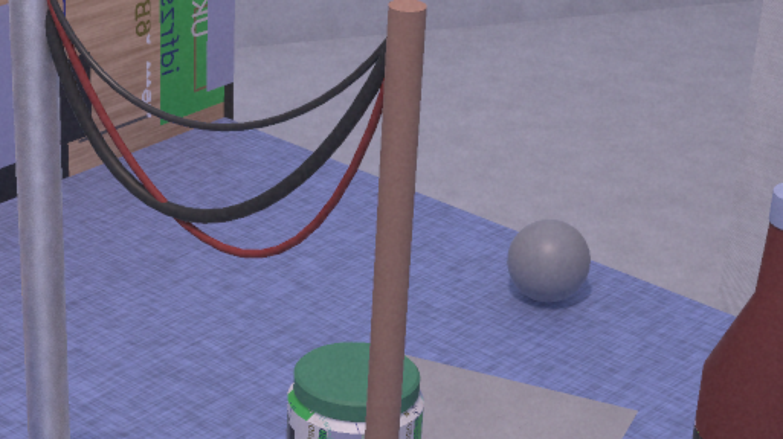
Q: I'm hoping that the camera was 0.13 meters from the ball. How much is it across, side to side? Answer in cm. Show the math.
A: Distance ≈ 157.6 cm
Opposite edges: (507, 260), (589, 260)
Apparent size = 589 − 507 = 82 px
Focal length ≈ 1980 px
Real size = distance × apparent size ÷ focal length = 157.6 × 82 ÷ 1980 = 6.5 cm
